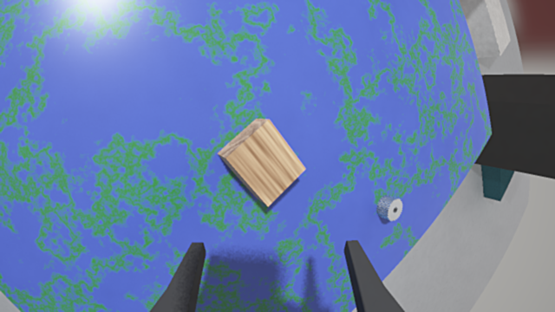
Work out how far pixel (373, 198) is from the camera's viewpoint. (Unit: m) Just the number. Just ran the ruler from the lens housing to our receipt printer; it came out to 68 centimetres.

0.256

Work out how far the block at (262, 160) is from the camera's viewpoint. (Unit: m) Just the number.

0.174

